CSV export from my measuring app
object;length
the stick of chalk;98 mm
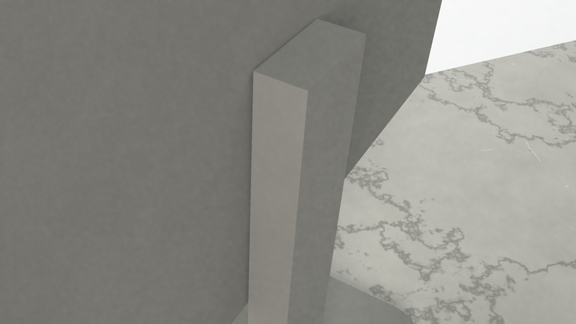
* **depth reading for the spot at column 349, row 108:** 295 mm
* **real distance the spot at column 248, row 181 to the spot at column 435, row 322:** 278 mm
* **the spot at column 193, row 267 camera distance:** 270 mm
